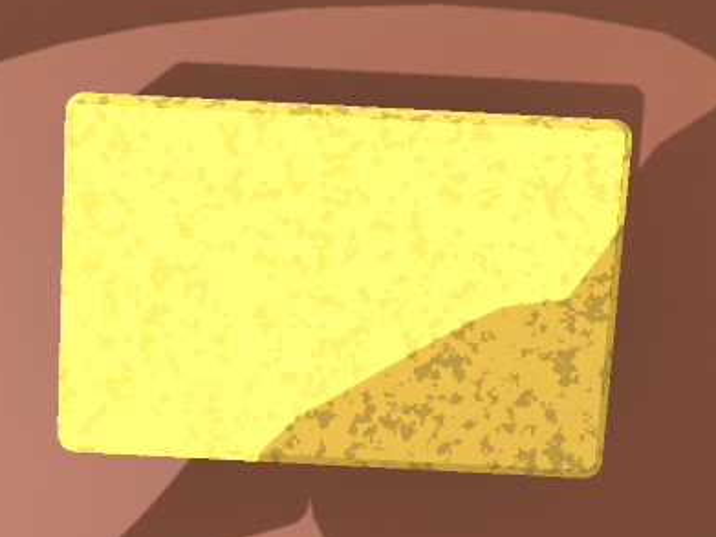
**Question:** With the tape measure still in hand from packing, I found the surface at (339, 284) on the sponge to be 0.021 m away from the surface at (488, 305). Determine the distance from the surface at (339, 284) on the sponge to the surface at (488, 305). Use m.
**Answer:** 0.021

